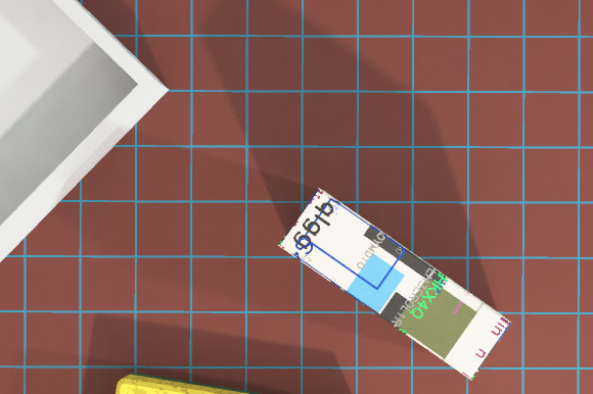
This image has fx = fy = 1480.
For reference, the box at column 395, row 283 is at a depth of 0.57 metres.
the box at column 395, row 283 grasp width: 0.027 metres
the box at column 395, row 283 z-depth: 0.57 metres
